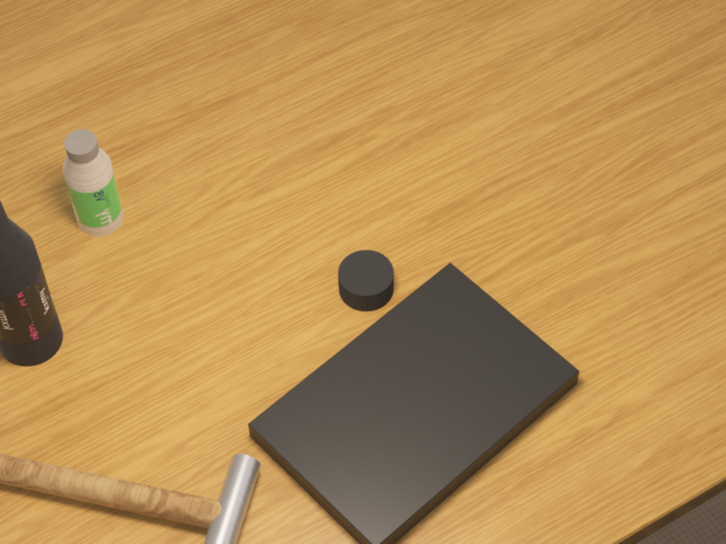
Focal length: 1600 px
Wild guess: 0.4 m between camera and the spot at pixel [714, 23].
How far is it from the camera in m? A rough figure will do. About 1.7 m.
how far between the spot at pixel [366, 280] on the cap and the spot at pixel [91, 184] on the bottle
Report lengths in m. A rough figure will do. Estimated: 0.3 m.
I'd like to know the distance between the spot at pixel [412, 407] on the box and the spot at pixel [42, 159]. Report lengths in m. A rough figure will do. Around 0.5 m, point to point.
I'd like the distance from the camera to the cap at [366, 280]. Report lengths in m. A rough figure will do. The cap at [366, 280] sits about 1.5 m away.
